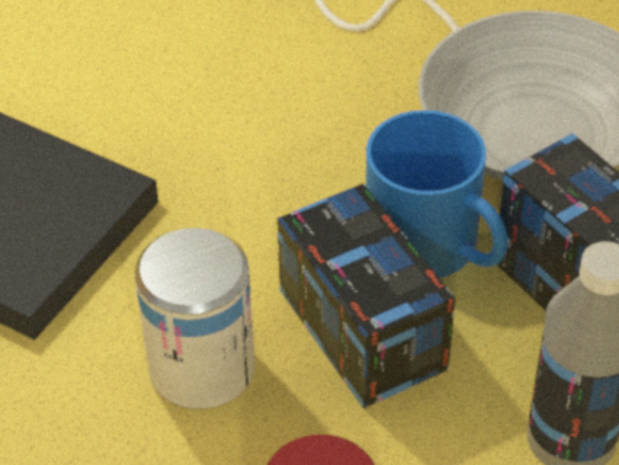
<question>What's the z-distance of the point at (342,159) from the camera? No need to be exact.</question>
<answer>48 inches.</answer>
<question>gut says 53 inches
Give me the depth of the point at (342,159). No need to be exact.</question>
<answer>48 inches.</answer>
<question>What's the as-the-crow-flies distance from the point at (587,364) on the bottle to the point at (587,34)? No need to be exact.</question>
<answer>16 inches.</answer>
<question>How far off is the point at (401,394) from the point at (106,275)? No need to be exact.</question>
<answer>9 inches.</answer>
